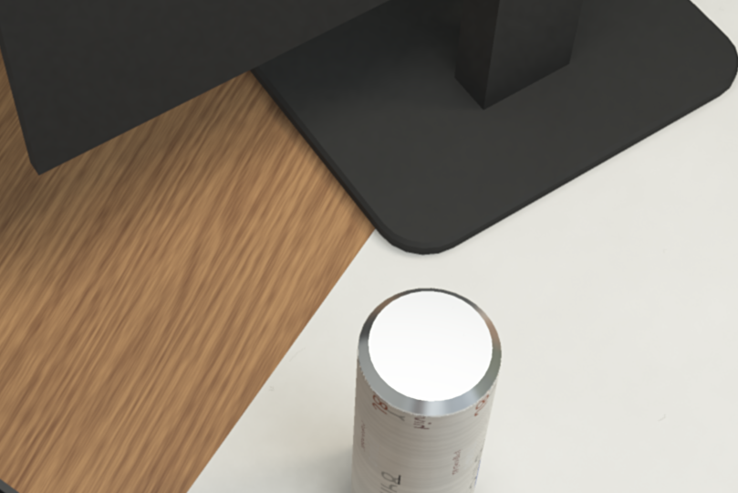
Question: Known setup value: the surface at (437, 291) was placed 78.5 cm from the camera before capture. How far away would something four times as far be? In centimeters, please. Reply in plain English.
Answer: That would be 314 cm.

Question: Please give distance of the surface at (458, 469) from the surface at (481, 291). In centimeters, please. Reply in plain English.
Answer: I get 19.7 cm.

